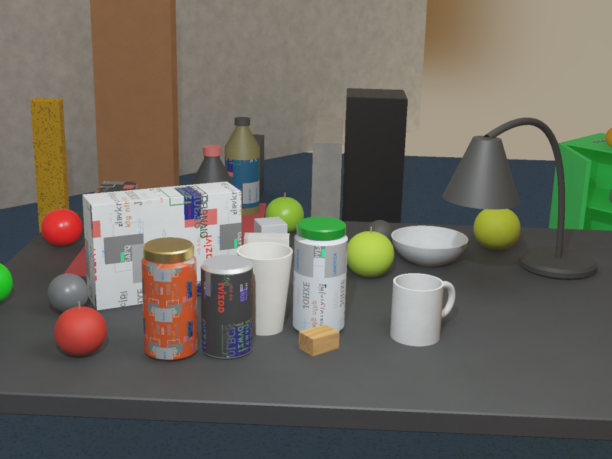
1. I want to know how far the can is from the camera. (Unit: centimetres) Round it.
About 111 centimeters
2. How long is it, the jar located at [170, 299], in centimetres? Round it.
About 16 centimeters
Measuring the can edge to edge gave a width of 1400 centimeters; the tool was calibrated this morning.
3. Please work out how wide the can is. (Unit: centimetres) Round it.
Roughly 6 centimeters. The 1400 centimeters figure must have the wrong number or unit.
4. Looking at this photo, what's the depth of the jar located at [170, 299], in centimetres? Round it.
About 109 centimeters
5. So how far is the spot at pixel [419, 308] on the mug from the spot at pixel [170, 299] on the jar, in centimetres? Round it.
About 33 centimeters
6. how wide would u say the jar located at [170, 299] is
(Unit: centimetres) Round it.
About 7 centimeters
